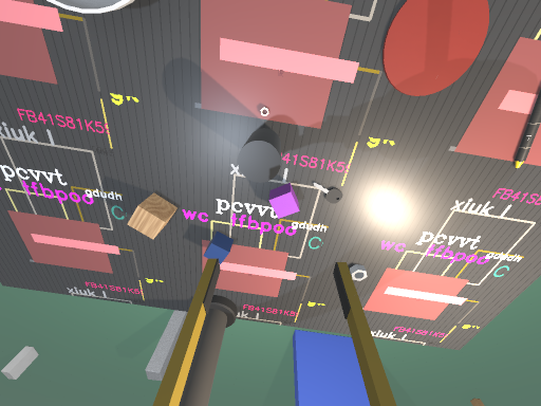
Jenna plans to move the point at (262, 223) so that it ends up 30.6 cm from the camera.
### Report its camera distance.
around 35.2 cm

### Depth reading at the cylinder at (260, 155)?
around 21.9 cm

